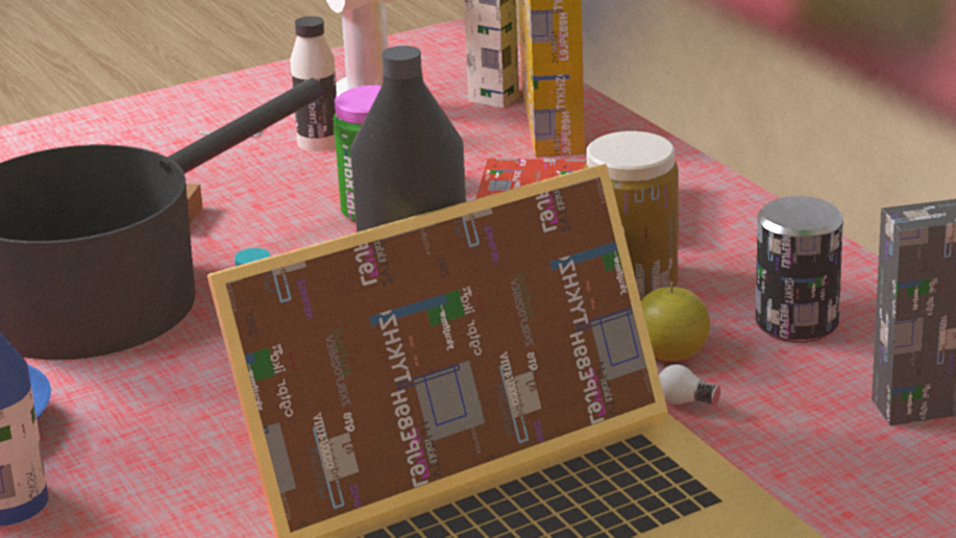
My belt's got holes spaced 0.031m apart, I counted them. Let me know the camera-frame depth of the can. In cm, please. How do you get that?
Real size ≈ 12.7 cm
Edges: (797, 342), (800, 196)
Size in pixels = √((800 - 797)² + (342 - 196)²) = 146 px
Focal length ≈ 2000 px
Depth = focal length × real size / size in pixels = 2000 × 12.7 / 146 = 174.0 cm
